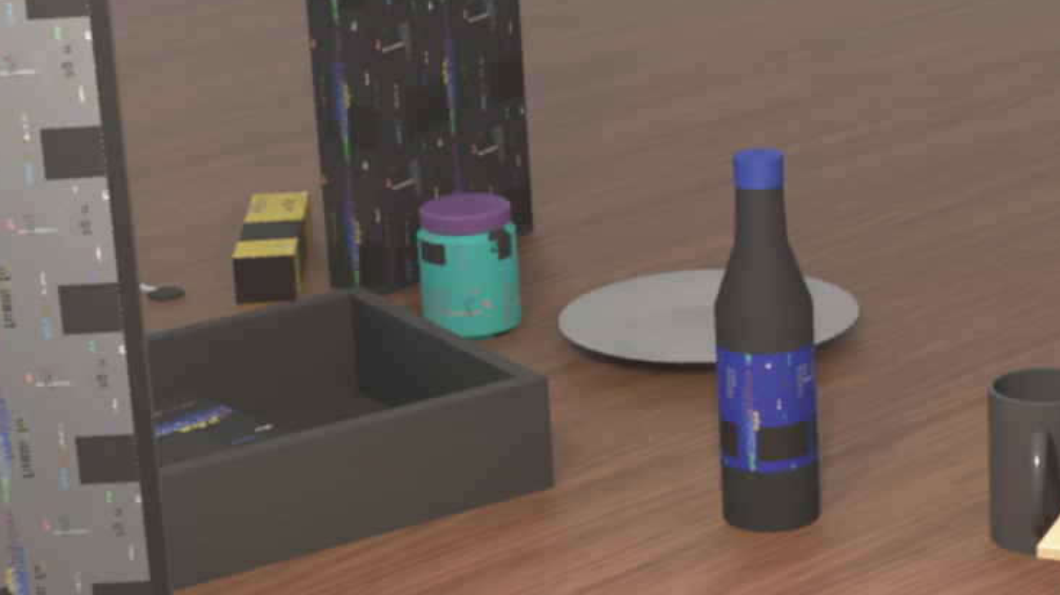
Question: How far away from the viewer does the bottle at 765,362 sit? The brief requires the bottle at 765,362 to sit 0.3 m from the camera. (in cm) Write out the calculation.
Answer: Actual size: about 23.8 cm
Edges: (757, 149), (772, 532)
Size in the image = sqrt((772 - 757)^2 + (532 - 149)^2) = 383 px
Focal length: about 2950 px
Distance from the camera = focal length * actual size / size in the image = 2950 * 23.8 / 383 = 183.3 cm
